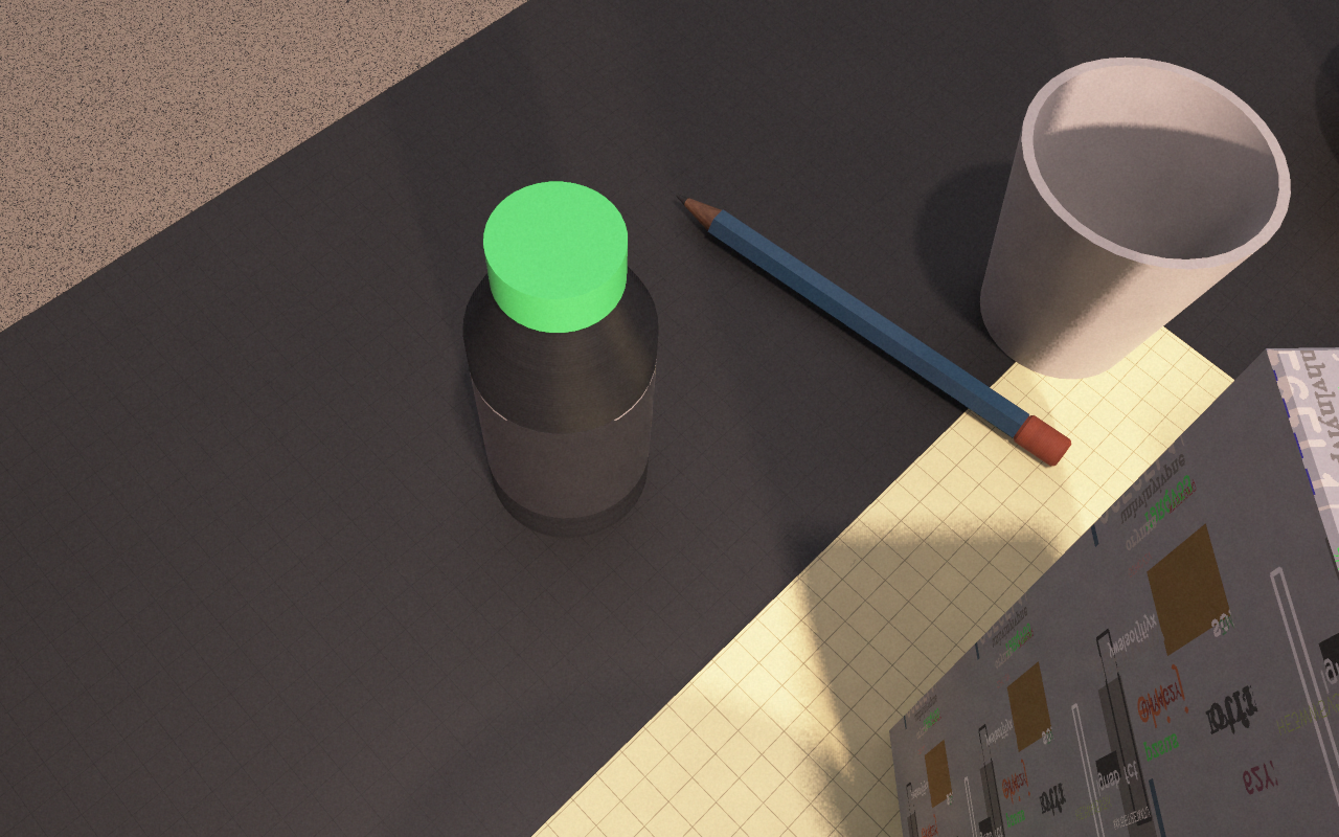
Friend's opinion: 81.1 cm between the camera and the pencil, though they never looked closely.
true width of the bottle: 4.3 cm.
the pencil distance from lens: 35.5 cm.
